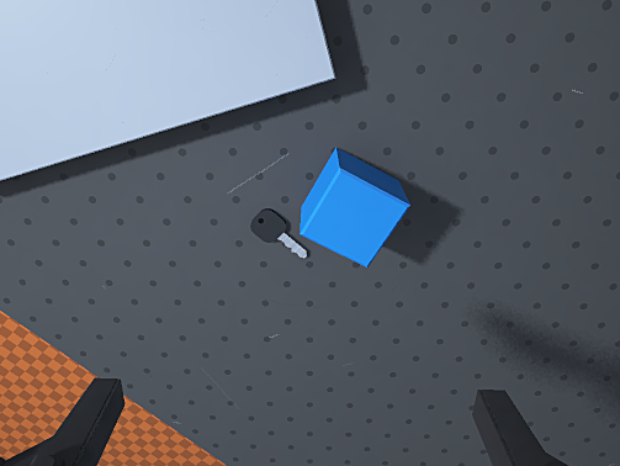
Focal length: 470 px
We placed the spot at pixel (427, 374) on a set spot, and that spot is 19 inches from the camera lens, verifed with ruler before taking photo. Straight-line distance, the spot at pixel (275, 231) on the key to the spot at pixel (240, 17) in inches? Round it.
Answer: 7
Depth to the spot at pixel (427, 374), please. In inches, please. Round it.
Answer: 19
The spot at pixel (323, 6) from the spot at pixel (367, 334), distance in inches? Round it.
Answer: 12
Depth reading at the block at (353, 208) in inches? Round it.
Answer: 14
